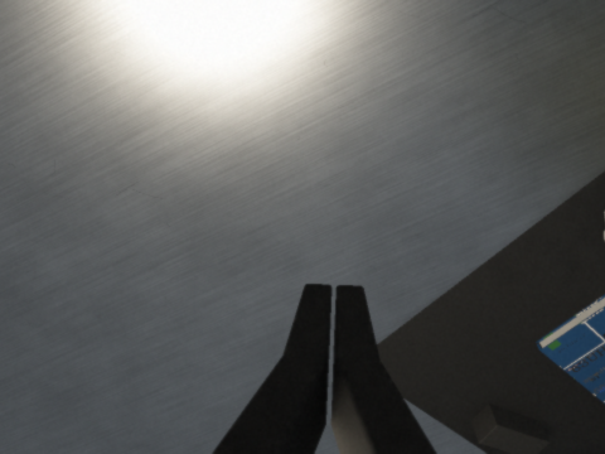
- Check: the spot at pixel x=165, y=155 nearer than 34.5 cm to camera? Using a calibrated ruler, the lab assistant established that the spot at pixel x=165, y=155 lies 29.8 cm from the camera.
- yep
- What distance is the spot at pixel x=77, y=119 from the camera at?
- 28.6 cm
